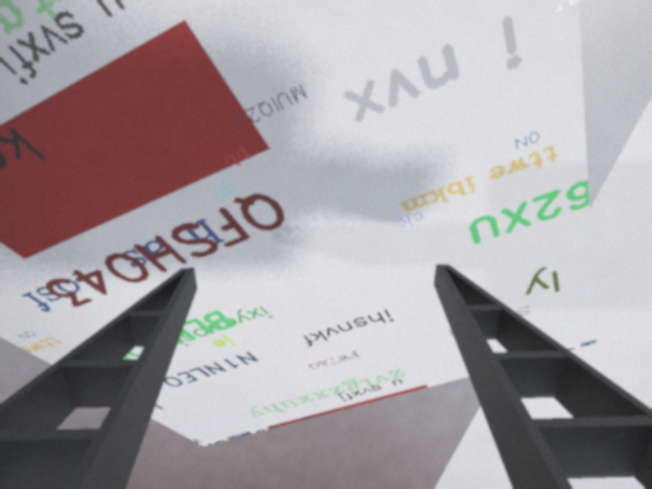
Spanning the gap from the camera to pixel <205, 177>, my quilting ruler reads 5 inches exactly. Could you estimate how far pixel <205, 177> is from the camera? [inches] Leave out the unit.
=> 5
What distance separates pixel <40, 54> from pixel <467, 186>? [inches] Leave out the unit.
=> 5
